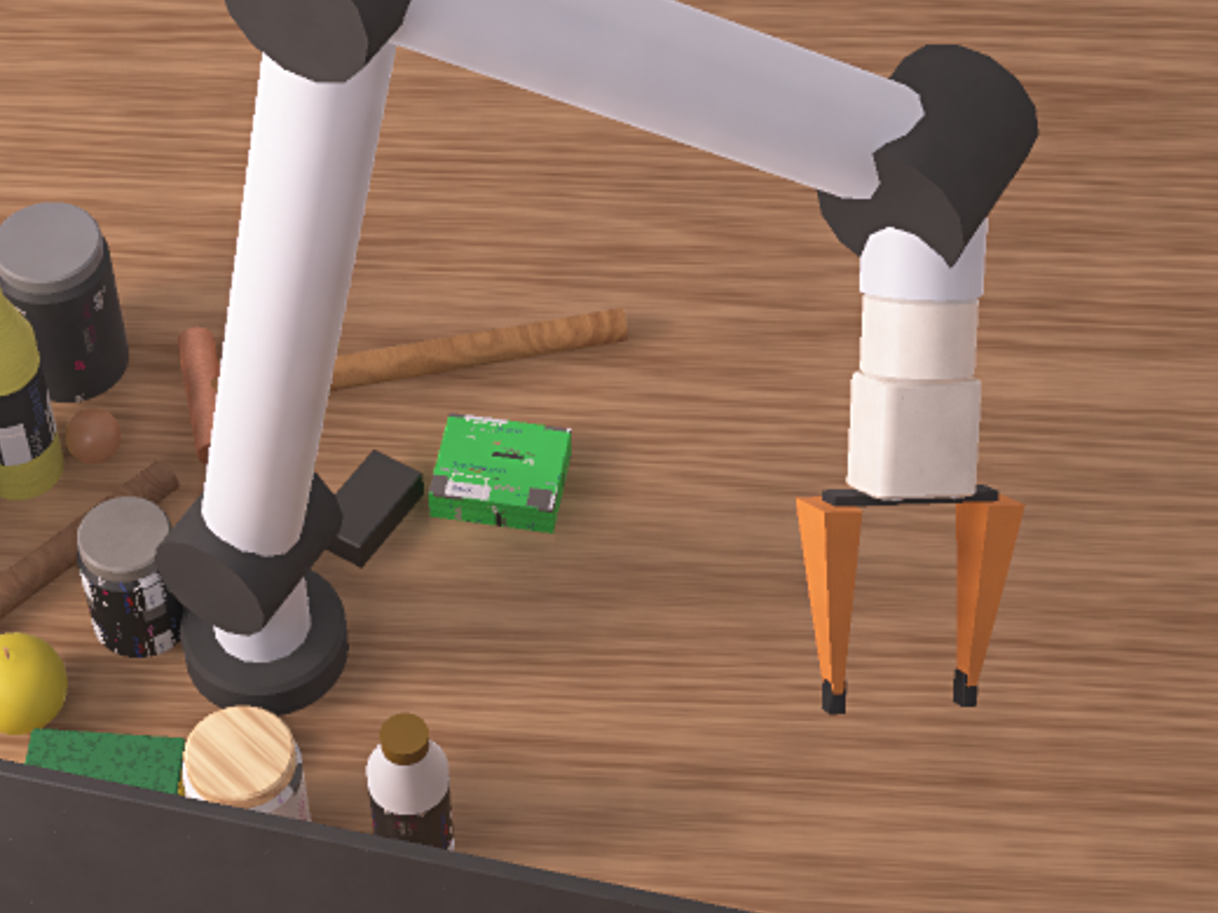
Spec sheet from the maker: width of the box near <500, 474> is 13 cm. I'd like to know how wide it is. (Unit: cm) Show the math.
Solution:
True size ≈ 13.0 cm, as given
No estimate is needed, so the answer is 13.0 cm.
